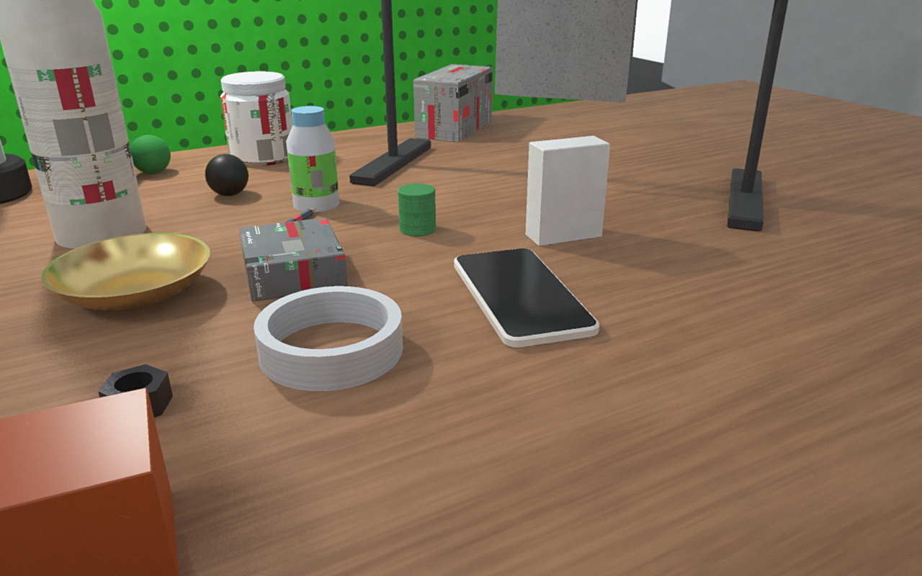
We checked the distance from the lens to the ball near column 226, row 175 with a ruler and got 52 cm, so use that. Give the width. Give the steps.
Depth: about 52.0 cm (as stated)
Opposite edges: (204, 174), (248, 174)
Apparent size = 248 - 204 = 44 px
Focal length: about 720 px
Real size = depth * apparent size / focal length = 52.0 * 44 / 720 = 3.2 cm
